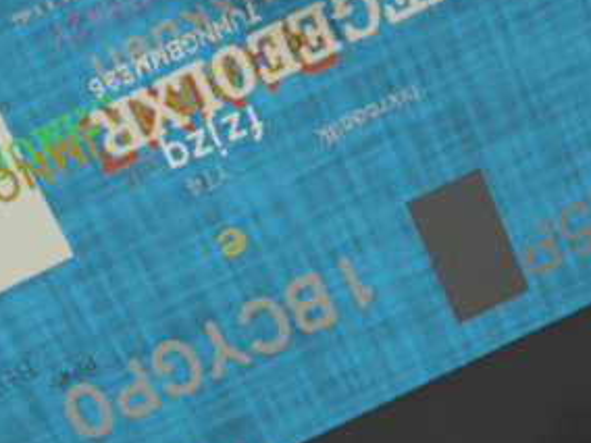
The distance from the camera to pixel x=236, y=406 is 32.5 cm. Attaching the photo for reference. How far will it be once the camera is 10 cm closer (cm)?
22.5 cm

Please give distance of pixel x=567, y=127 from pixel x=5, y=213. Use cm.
approx. 18.6 cm

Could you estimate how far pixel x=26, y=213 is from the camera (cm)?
approx. 29.8 cm

